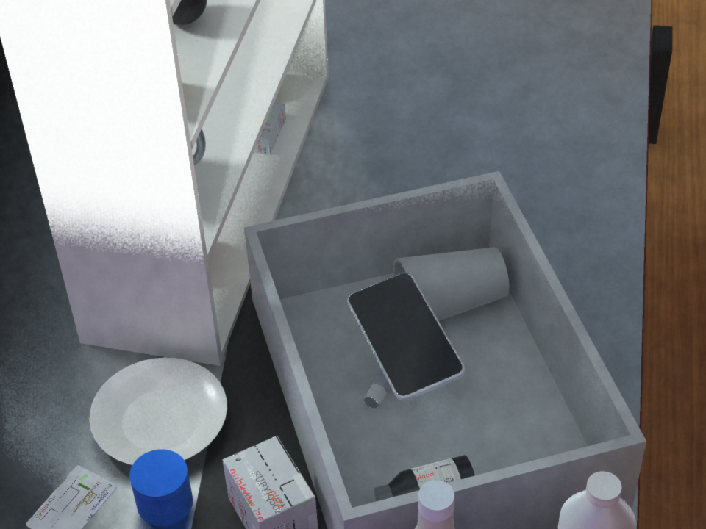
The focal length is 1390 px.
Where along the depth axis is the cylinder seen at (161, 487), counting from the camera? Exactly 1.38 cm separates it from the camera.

Roughly 1.38 metres. The 1.38 cm figure must have the wrong number or unit.

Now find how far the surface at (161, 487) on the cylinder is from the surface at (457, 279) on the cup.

~0.4 metres

